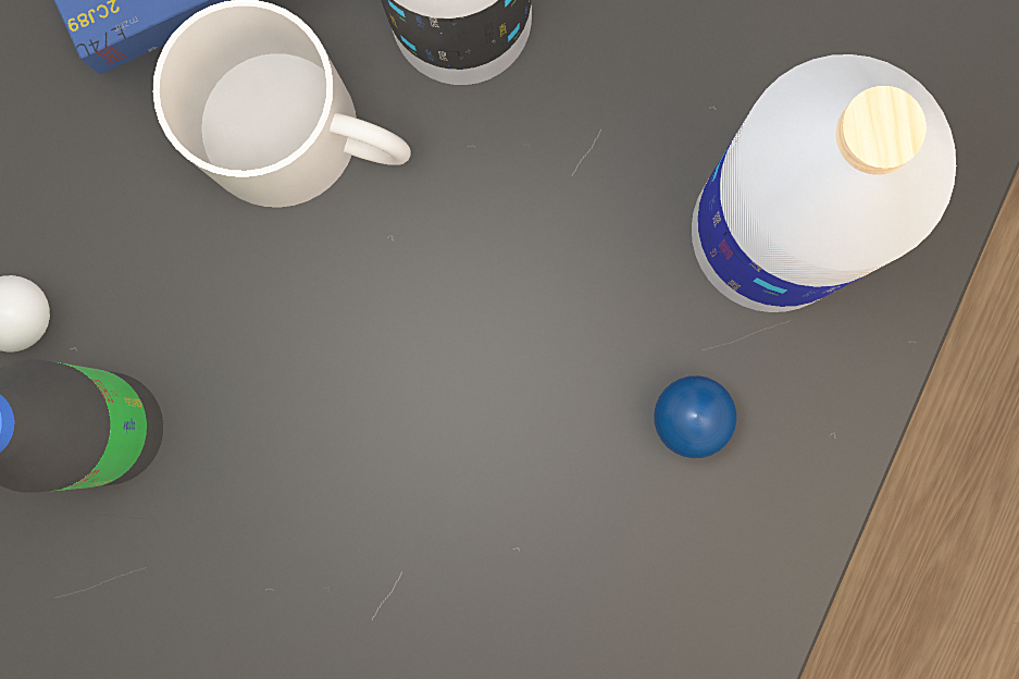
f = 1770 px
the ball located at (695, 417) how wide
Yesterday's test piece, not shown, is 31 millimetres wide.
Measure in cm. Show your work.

Depth ≈ 90.4 cm
Opposite edges: (666, 445), (724, 388)
Apparent span = sqrt((724 - 666)^2 + (445 - 388)^2) = 81 px
True span = depth * apparent span / focal length = 90.4 * 81 / 1770 = 4.1 cm
